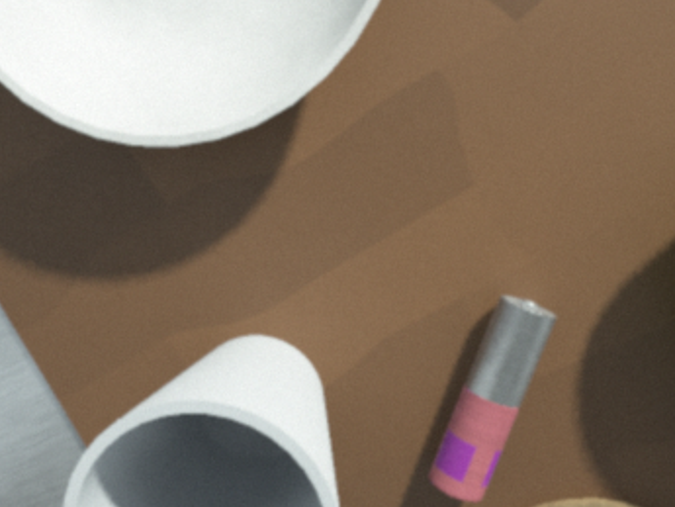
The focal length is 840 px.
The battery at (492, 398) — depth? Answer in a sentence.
The depth is 26.7cm.
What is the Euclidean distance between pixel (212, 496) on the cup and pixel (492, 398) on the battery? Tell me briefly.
9.2cm
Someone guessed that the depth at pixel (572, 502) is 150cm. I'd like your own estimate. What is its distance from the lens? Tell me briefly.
Somewhere near 28.7cm.
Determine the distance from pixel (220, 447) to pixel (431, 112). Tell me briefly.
approx 13.3cm
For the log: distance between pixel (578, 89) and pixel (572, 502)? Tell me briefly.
Straight line: 13.5cm.
